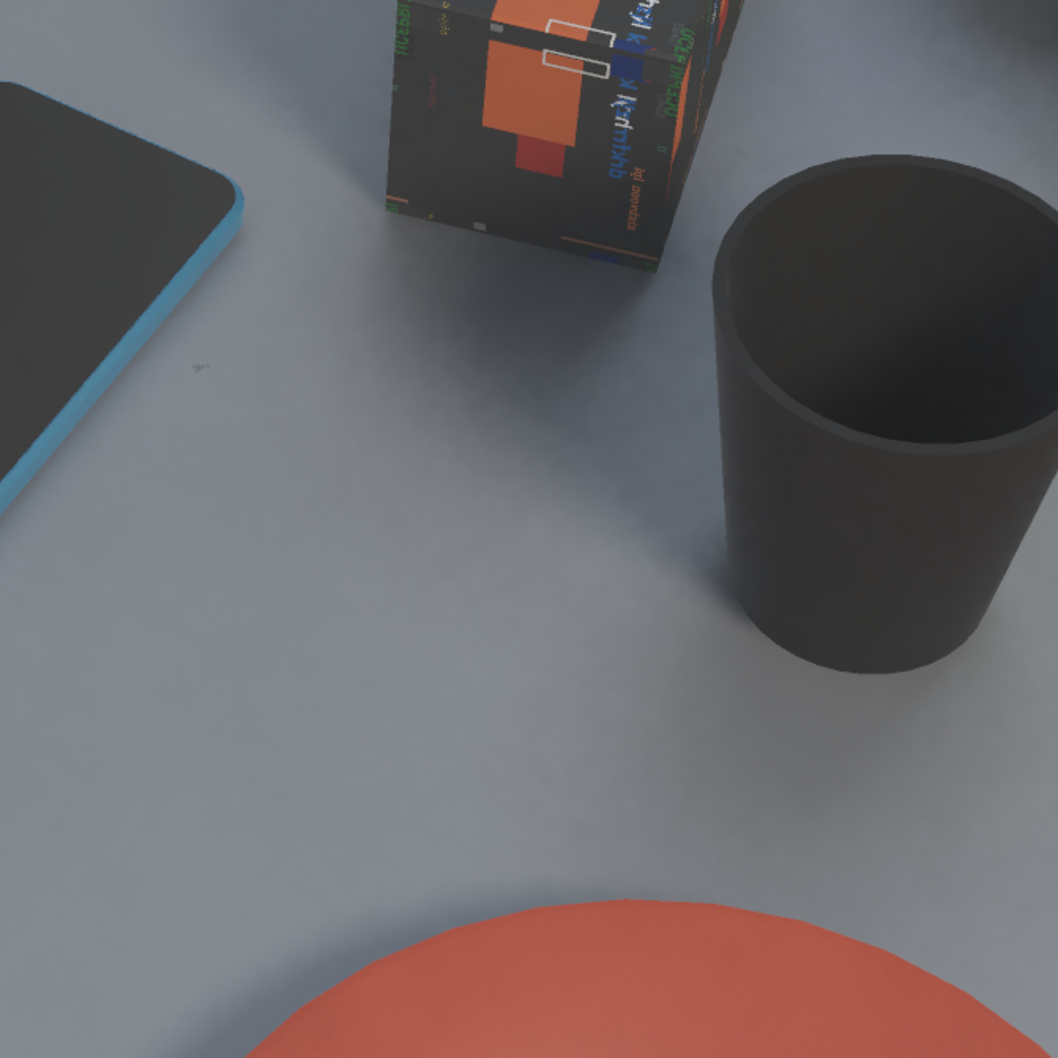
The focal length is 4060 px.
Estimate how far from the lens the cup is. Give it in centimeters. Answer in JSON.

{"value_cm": 90}

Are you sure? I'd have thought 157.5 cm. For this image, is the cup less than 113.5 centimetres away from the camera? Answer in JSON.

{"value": true}

